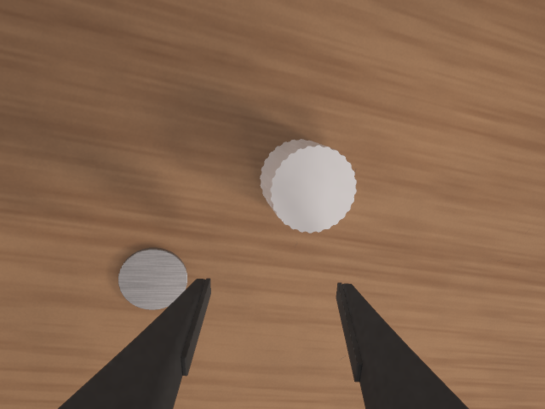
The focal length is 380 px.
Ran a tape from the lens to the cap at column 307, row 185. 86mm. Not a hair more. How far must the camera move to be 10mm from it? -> 76mm.
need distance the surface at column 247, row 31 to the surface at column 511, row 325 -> 126mm.
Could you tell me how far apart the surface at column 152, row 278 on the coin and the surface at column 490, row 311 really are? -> 108mm.
